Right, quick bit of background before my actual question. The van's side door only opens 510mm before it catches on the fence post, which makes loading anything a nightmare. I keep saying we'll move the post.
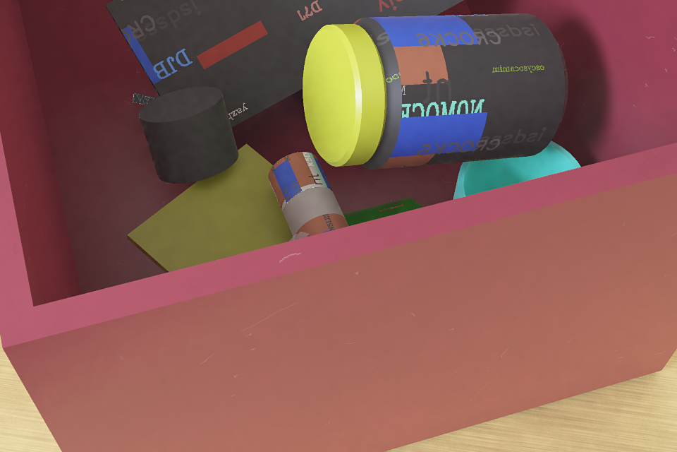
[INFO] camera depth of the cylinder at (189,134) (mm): 533
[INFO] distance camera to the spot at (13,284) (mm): 369
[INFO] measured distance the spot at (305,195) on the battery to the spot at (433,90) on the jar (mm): 80
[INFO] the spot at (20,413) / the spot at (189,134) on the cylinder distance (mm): 176
